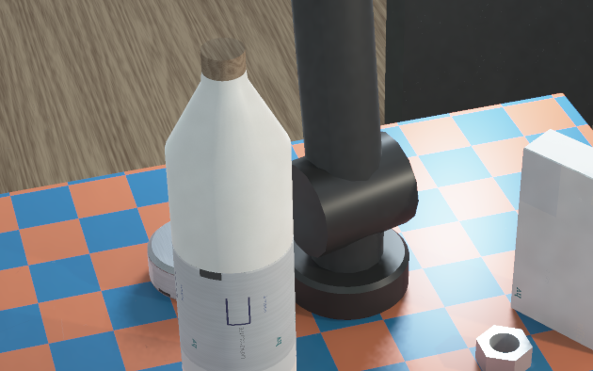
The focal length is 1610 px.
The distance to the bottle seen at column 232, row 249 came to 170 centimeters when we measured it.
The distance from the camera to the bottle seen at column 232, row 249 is 170 centimeters.
